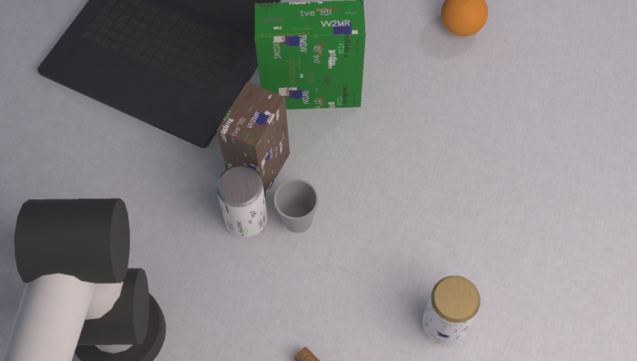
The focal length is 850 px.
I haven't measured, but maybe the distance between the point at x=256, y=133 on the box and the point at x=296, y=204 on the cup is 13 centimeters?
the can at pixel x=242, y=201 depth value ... 120 centimeters.
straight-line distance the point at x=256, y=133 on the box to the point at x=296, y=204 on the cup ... 18 centimeters.
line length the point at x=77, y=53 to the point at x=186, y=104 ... 22 centimeters.
